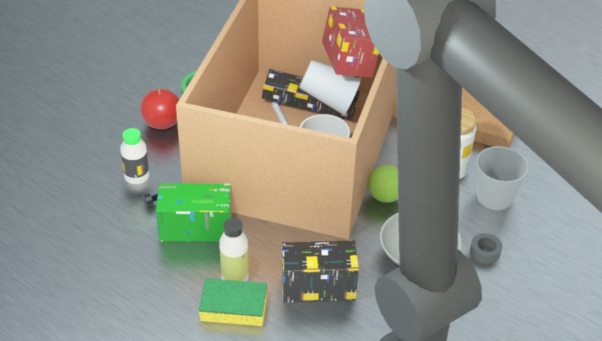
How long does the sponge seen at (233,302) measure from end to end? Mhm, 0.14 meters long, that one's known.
0.14 meters.
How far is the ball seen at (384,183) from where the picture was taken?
About 2.38 meters.
